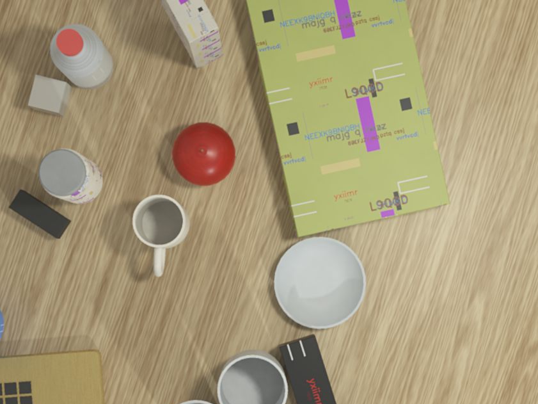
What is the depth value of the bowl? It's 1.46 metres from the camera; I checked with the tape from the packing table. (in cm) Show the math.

Depth = 146.0 cm (from the question)
There's nothing to calculate: the depth is 146.0 cm.
